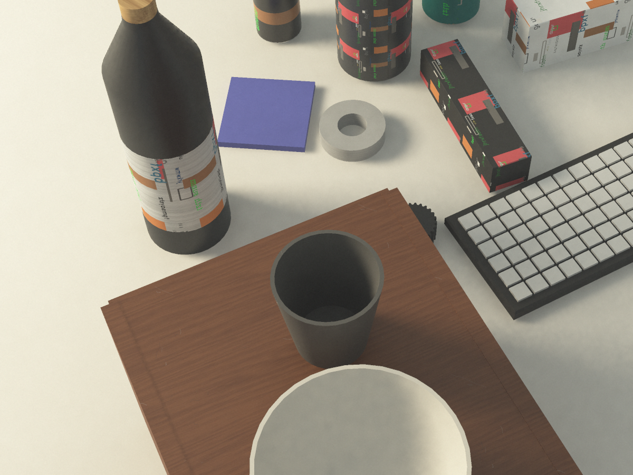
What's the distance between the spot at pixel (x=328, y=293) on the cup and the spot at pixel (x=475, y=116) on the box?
~403 millimetres
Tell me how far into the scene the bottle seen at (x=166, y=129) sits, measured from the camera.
~980 millimetres
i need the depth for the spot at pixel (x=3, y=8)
~1357 millimetres
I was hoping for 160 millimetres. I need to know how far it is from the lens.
~1357 millimetres
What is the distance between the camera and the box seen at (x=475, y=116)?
~1172 millimetres
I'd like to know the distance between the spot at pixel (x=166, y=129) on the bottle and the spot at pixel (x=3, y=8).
~488 millimetres
